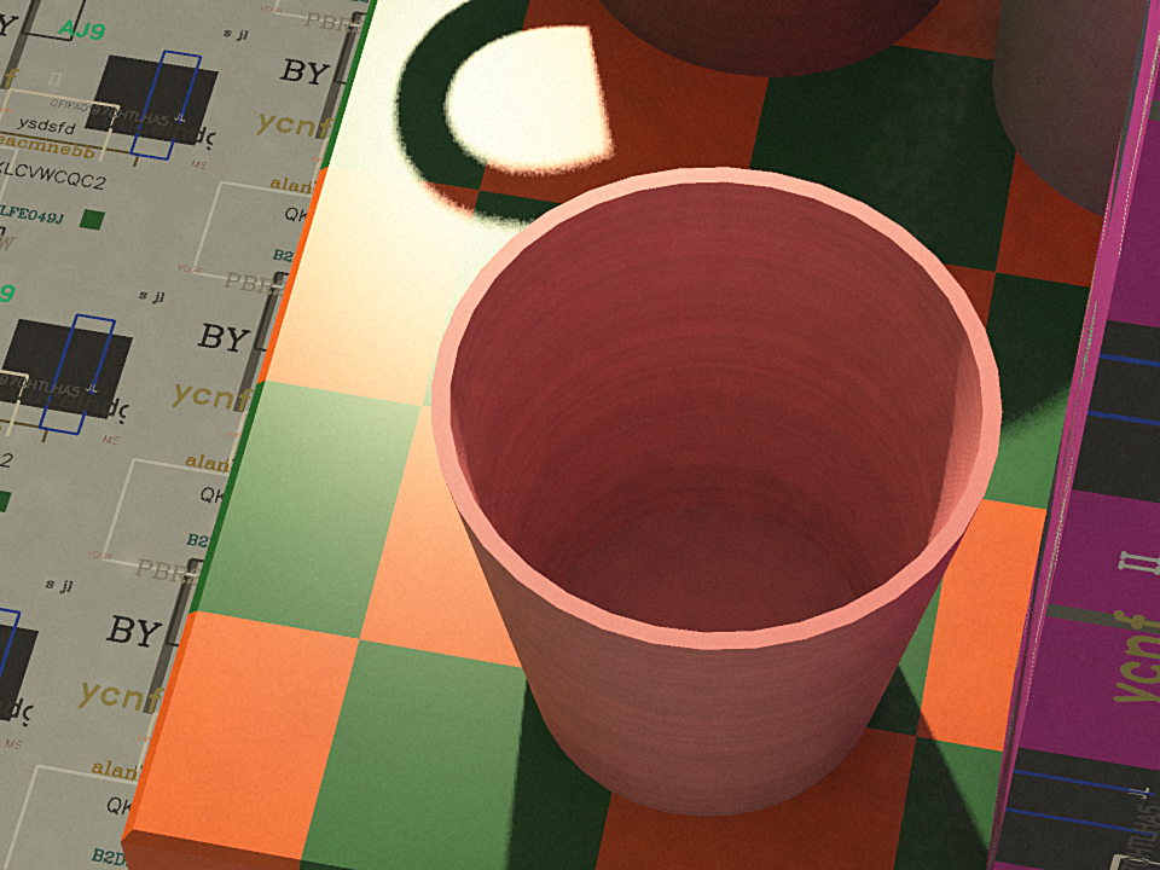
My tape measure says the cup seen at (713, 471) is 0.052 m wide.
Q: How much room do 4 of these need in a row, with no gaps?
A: 0.208 m
